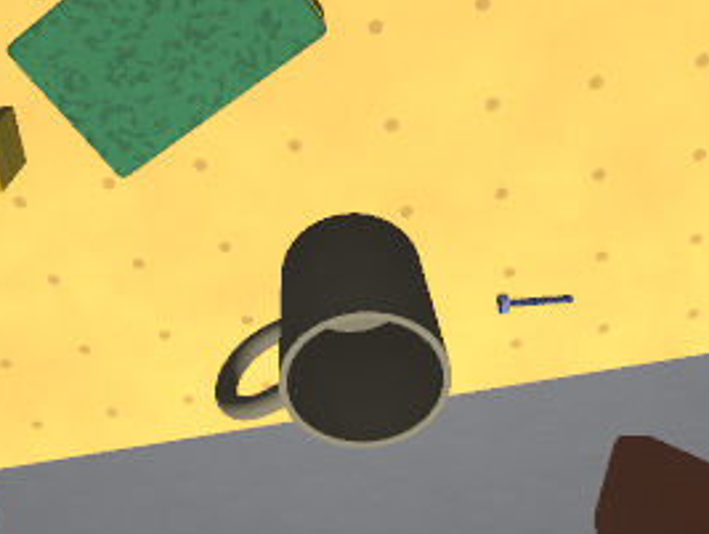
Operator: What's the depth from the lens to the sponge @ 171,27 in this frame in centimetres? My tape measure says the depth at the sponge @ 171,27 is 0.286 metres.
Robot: 28.6cm.
